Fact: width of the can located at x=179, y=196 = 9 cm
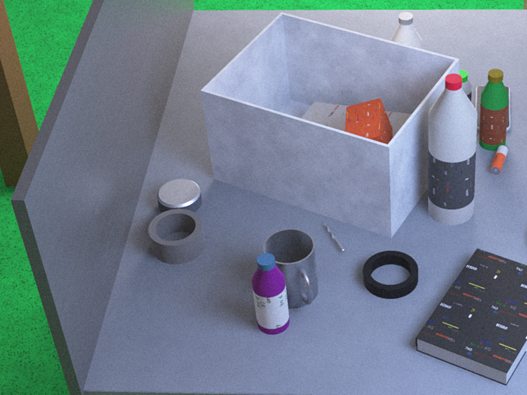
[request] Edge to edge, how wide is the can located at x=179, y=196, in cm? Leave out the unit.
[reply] 9
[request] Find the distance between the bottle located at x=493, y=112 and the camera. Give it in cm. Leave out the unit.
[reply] 248
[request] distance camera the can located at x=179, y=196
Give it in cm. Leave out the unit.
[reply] 242
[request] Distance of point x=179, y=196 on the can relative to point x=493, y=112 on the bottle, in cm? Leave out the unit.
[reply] 67
